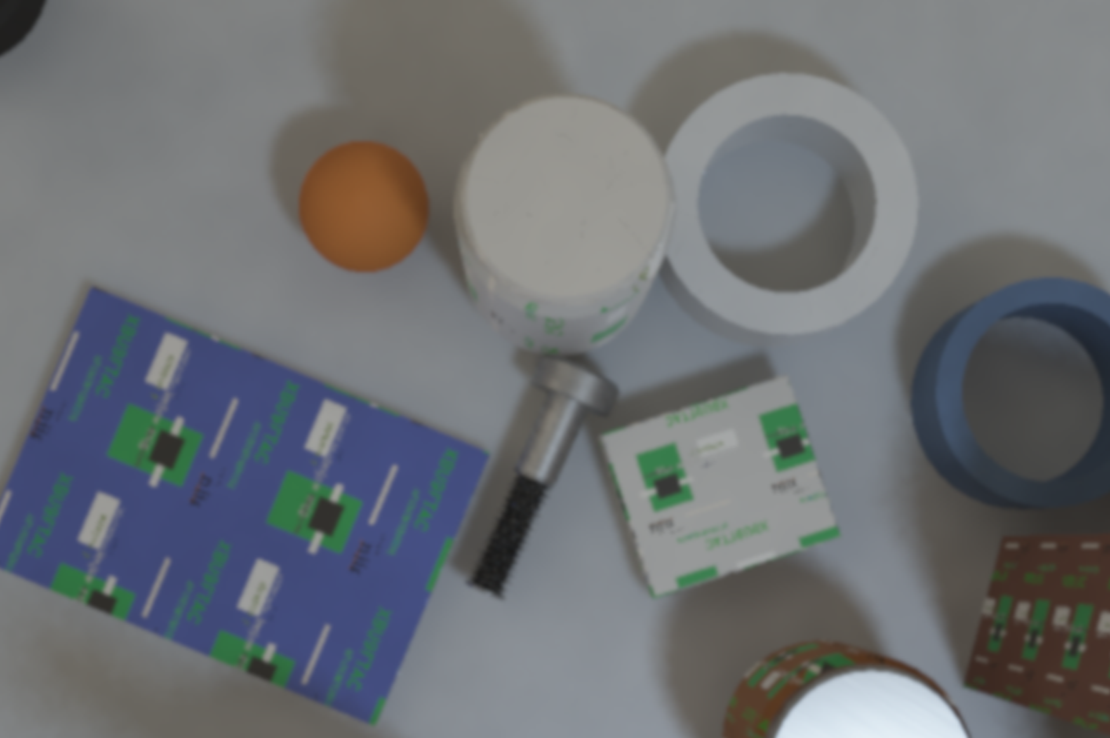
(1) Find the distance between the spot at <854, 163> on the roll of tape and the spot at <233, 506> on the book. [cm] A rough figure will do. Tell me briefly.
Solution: Close to 31 cm.
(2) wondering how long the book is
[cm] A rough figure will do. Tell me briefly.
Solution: around 19 cm
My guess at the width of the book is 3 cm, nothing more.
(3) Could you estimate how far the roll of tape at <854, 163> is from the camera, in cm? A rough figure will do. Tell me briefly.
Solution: 74 cm, roughly.
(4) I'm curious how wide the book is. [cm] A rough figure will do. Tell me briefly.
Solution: Just about 13 cm.
